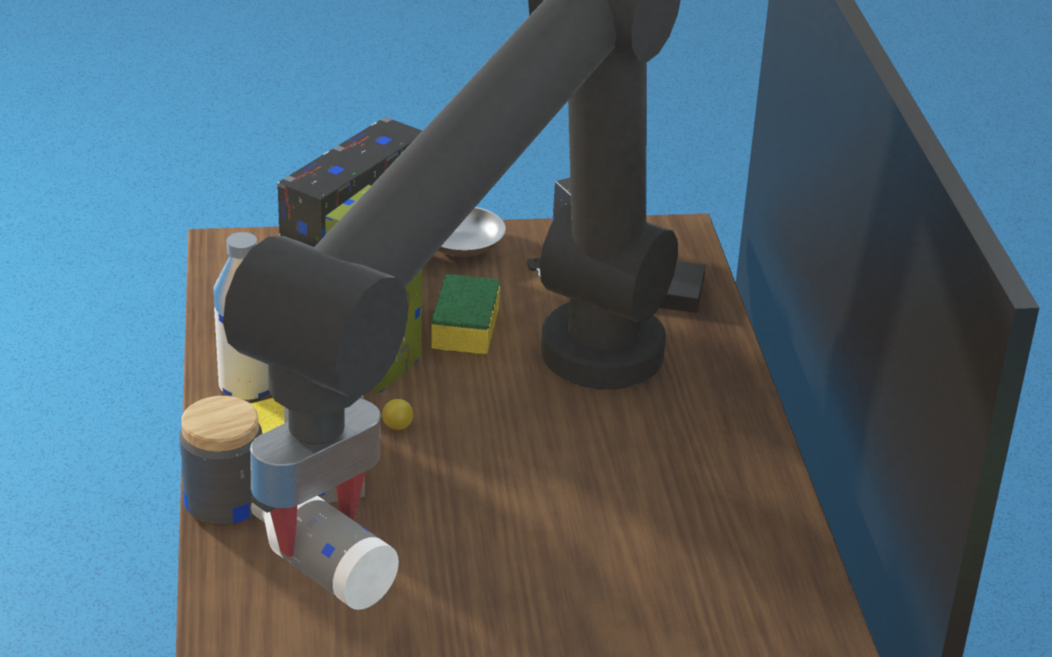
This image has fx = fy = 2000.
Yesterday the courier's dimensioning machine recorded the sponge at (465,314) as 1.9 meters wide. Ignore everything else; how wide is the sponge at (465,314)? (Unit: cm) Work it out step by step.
1.9 meters can't be right, so I'll go by the picture.
Distance from the camera ≈ 217.7 cm
Opposite edges: (434, 310), (495, 317)
Size in pixels = √((495 − 434)² + (317 − 310)²) = 61 px
Real size = distance from the camera × size in pixels / focal length = 217.7 × 61 / 2000 = 6.6 cm
